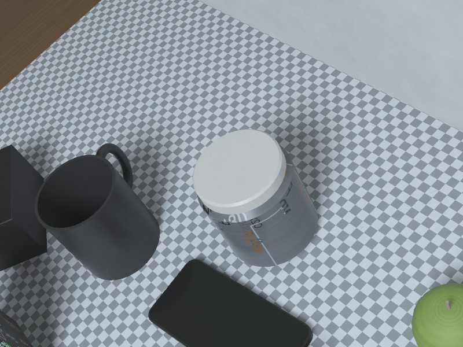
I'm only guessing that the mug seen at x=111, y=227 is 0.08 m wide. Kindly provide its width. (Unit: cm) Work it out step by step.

Depth ≈ 73.1 cm
Endpoints: (56, 238), (139, 198)
Apparent size = sqrt((139 - 56)^2 + (238 - 198)^2) = 92 px
Focal length ≈ 770 px
Real size = depth * apparent size / focal length = 73.1 * 92 / 770 = 8.7 cm
